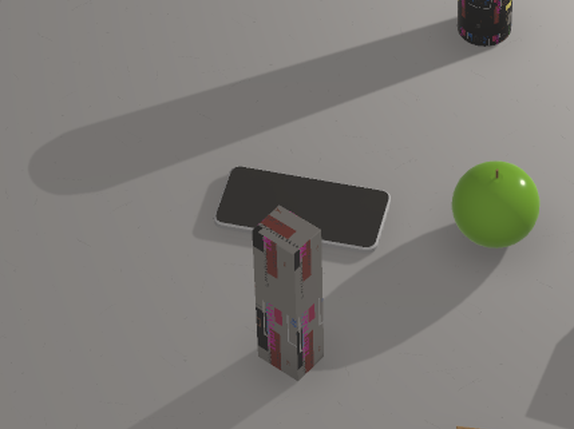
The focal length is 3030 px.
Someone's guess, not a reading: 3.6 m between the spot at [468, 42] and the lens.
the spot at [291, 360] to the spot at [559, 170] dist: 0.4 m
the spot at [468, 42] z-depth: 3 m
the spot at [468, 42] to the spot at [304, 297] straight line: 0.4 m
